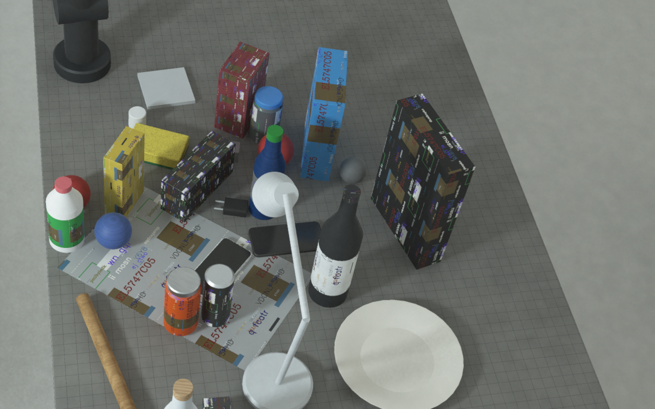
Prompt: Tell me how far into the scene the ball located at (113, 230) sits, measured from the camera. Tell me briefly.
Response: Roughly 2.06 m.

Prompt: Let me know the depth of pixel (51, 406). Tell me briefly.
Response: Somewhere near 2.77 m.

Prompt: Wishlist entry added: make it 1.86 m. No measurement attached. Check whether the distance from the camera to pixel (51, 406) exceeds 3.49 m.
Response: no

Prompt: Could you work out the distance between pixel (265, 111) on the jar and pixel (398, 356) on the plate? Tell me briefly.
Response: Around 0.58 m.

